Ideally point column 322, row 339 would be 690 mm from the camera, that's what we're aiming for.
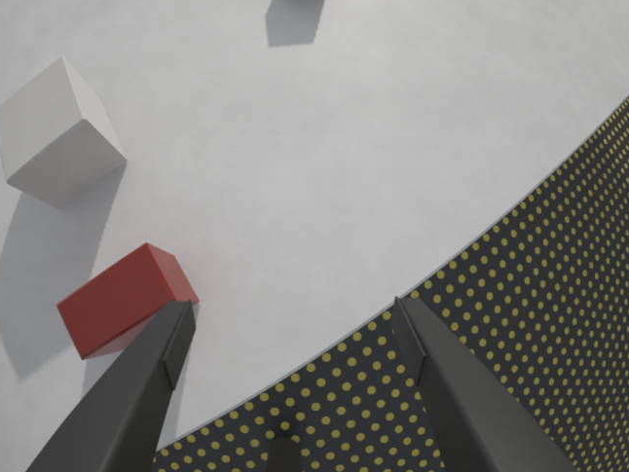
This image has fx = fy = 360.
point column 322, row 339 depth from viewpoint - 188 mm.
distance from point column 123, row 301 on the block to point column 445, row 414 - 135 mm.
